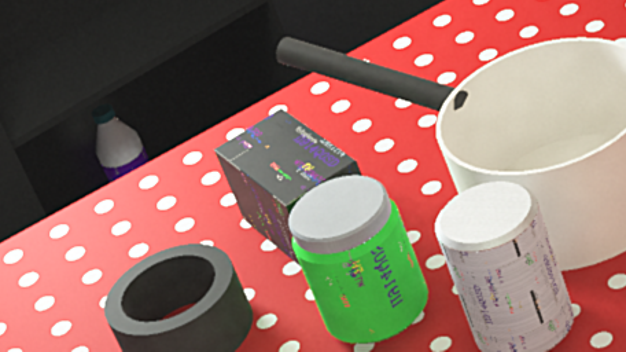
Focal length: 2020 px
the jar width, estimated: 0.08 metres
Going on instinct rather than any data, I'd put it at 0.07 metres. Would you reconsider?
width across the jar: 0.08 metres
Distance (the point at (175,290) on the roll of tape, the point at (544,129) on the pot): 0.32 metres
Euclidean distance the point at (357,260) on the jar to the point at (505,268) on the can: 0.12 metres
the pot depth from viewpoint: 1.63 metres
